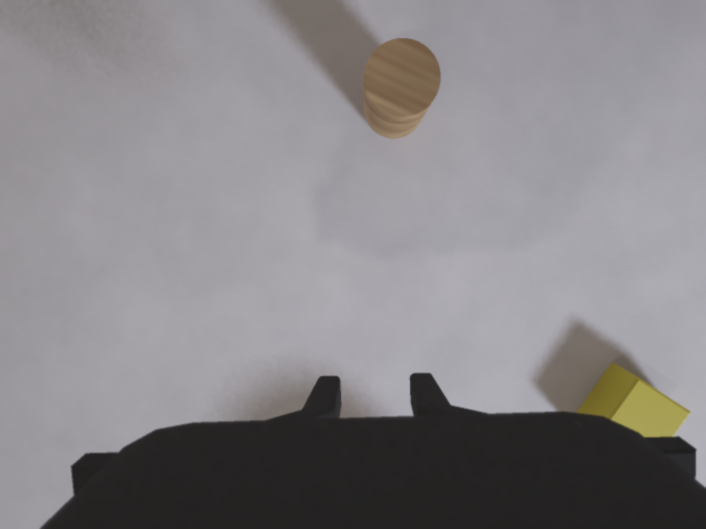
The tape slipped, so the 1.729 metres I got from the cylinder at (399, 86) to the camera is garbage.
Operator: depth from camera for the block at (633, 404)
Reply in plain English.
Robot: Close to 0.268 metres.
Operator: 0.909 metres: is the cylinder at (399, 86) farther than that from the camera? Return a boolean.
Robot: False
